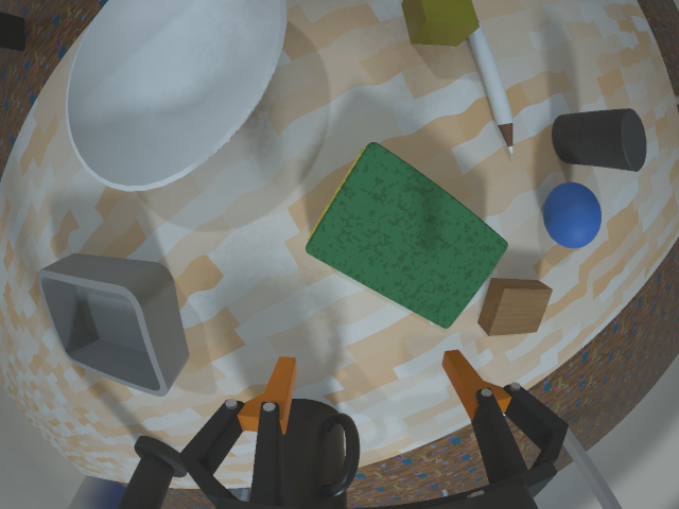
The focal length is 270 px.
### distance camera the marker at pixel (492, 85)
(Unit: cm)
13.3 cm

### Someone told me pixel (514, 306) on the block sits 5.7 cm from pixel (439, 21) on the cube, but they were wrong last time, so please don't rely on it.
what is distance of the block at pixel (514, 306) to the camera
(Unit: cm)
17.4 cm

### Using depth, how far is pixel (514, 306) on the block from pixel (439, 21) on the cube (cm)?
19.8 cm

